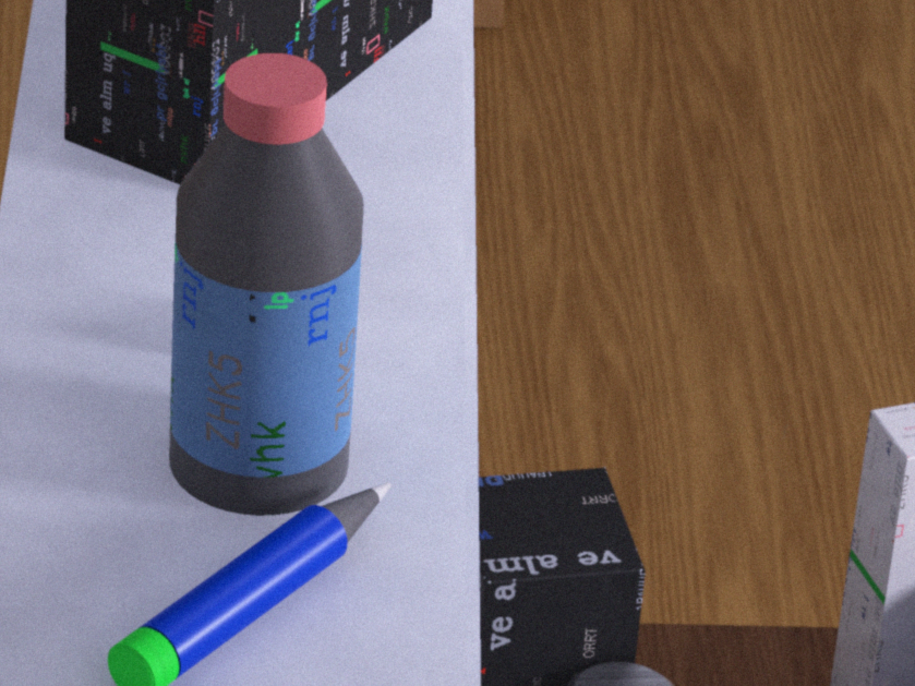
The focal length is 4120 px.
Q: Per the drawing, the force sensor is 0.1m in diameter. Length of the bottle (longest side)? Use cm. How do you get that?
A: Distance from the camera ≈ 124.4 cm
Edges: (254, 515), (277, 53)
Span in the image = √((277 − 254)² + (515 − 53)²) = 463 px
Real span = distance from the camera × span in the image ÷ focal length = 124.4 × 463 ÷ 4120 = 14.0 cm
